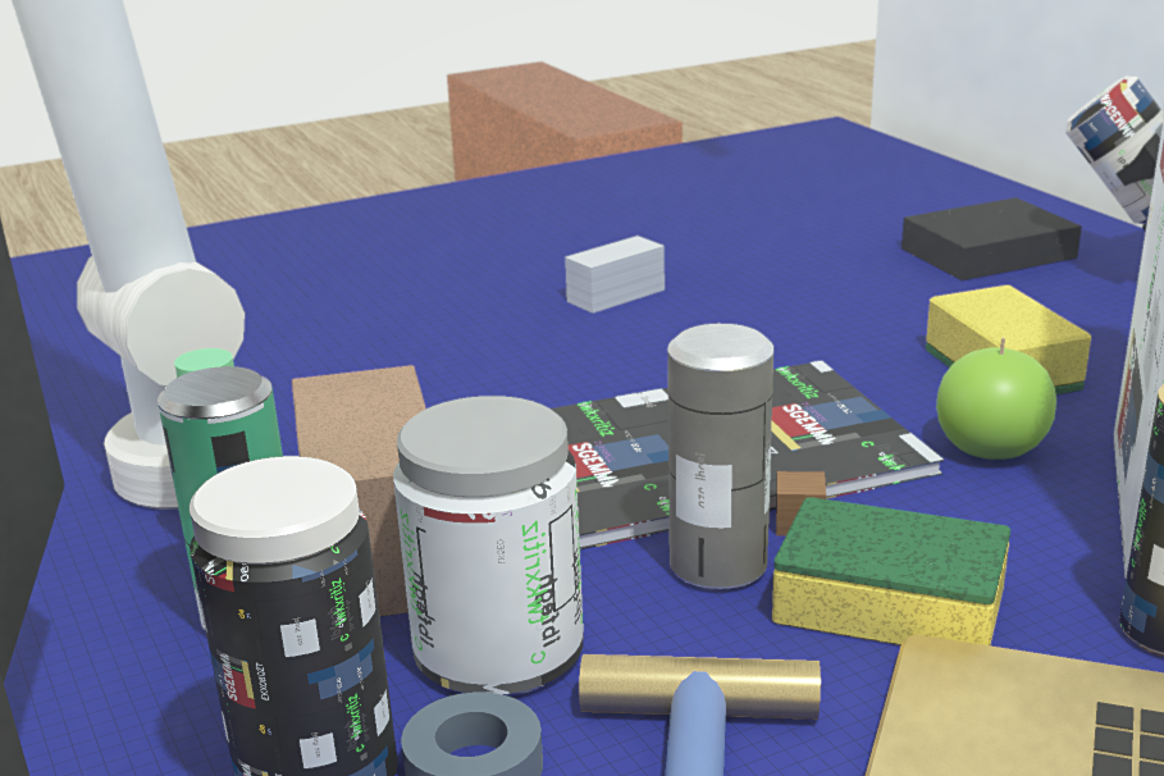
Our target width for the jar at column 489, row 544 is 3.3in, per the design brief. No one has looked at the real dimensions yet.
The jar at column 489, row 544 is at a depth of 25.5in.
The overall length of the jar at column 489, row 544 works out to 5.5in.
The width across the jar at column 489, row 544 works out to 3.2in.
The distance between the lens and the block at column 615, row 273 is 44.2in.
